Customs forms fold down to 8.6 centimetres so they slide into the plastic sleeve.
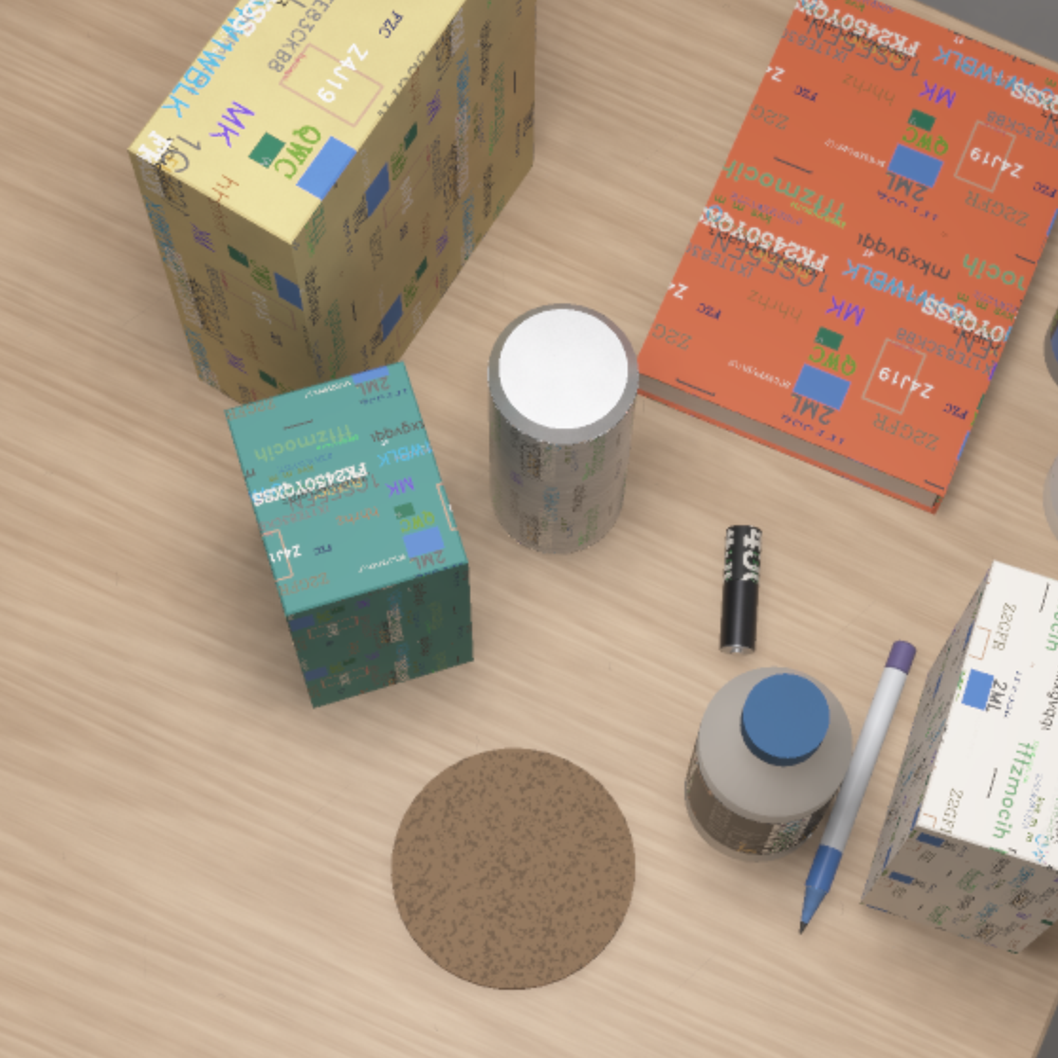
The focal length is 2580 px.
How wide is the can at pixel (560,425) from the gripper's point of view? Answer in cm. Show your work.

Distance ≈ 91.2 cm
Endpoints: (490, 428), (632, 428)
Apparent size = 632 − 490 = 142 px
Real size = distance × apparent size ÷ focal length = 91.2 × 142 ÷ 2580 = 5.0 cm
